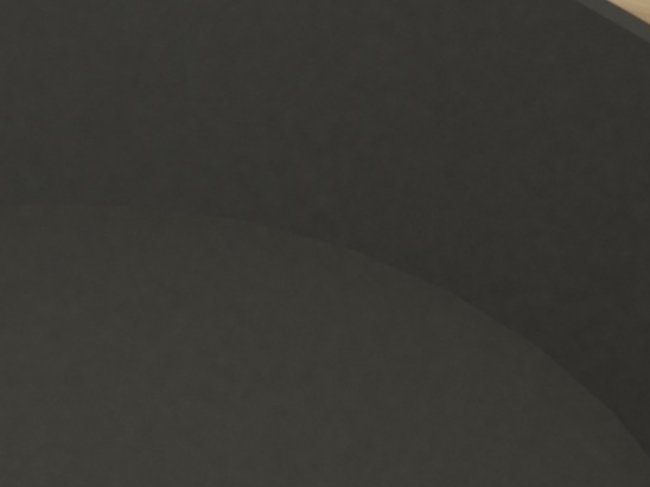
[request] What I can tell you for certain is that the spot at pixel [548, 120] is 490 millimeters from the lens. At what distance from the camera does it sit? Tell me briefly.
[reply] The range from the camera to the spot at pixel [548, 120] is 490 millimeters.
